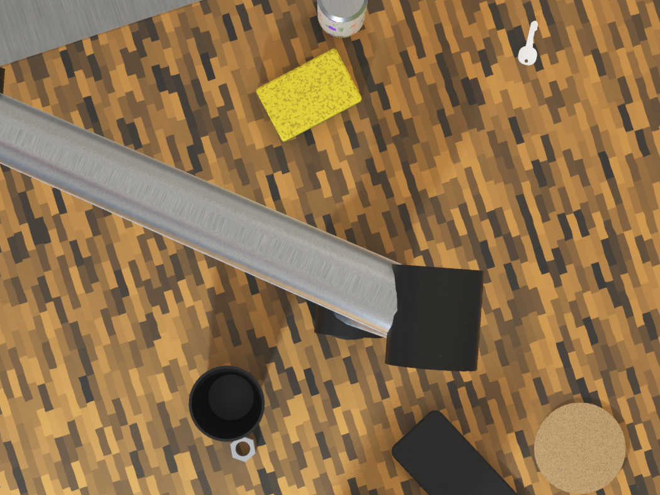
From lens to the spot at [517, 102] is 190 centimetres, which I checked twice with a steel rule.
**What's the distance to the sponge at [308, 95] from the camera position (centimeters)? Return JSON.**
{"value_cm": 187}

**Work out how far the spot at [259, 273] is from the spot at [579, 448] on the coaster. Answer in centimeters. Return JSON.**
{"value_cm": 65}

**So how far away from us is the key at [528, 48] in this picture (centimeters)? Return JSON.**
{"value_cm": 190}

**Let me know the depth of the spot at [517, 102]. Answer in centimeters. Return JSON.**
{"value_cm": 190}

